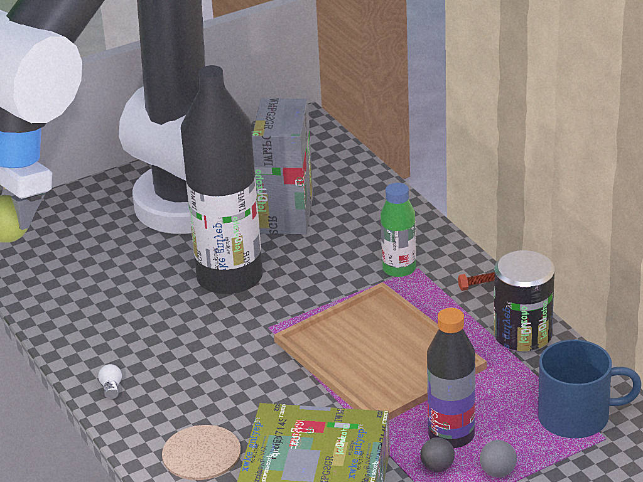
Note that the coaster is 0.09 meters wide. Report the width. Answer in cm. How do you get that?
Actual span ≈ 9.0 cm (your figure)
So the width is 9.0 cm.
